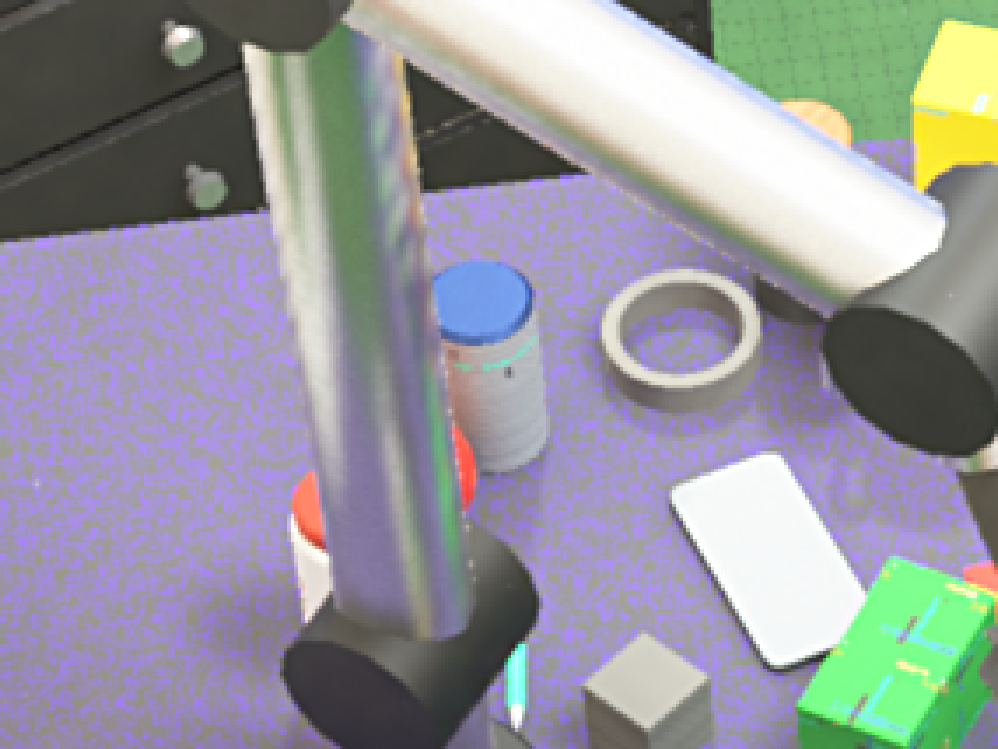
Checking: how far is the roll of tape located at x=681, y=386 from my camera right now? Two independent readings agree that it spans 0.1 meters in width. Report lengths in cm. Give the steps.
Physical size ≈ 10.0 cm (given)
Edges: (604, 341), (758, 341)
Size in pixels = 758 - 604 = 154 px
Focal length ≈ 6650 px
Distance from the camera = focal length × physical size / size in pixels = 6650 × 10.0 / 154 = 431.8 cm
